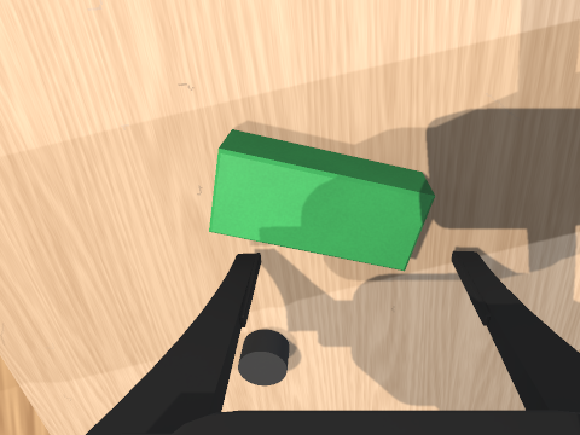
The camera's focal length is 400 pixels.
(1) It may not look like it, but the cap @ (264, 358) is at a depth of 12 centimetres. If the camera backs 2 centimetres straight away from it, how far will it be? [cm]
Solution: 14 centimetres
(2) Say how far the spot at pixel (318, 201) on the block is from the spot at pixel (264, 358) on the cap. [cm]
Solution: 5.7 centimetres
